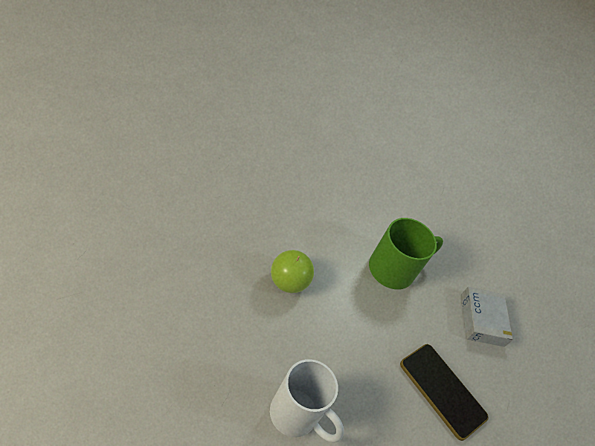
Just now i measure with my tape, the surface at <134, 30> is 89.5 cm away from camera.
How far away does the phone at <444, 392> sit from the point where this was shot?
roughly 62 cm

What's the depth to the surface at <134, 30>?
89.5 cm

